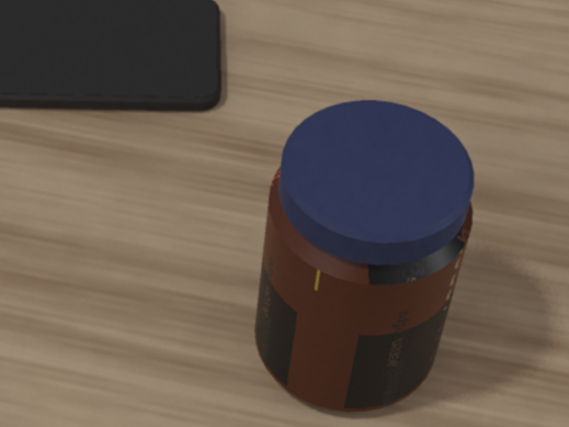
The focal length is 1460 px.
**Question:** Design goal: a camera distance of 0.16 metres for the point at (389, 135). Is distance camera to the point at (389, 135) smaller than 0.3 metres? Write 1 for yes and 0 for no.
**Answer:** 0

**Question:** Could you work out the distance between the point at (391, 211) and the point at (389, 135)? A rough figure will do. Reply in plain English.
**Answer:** It comes to 0.03 metres.

